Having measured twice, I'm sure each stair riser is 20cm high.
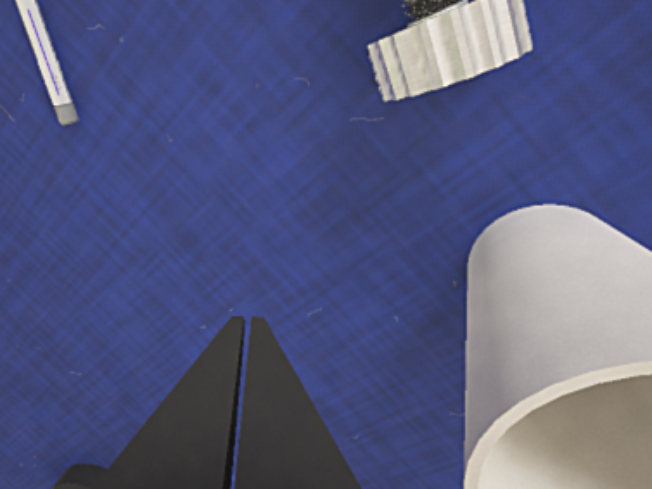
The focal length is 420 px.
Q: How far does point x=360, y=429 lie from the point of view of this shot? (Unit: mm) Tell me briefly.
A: 260 mm.
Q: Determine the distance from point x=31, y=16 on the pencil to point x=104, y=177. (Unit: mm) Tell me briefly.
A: About 81 mm, straight-line.
